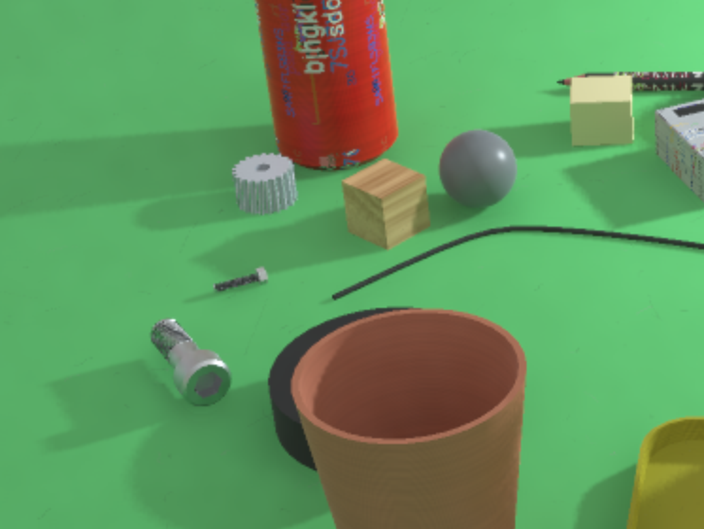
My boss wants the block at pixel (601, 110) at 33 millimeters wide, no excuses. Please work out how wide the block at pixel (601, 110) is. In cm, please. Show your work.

Distance from the camera ~ 108.4 cm
Opposite edges: (570, 110), (631, 110)
Apparent span = 631 - 570 = 61 px
Focal length ~ 1890 px
True span = distance from the camera * apparent span / focal length = 108.4 * 61 / 1890 = 3.5 cm
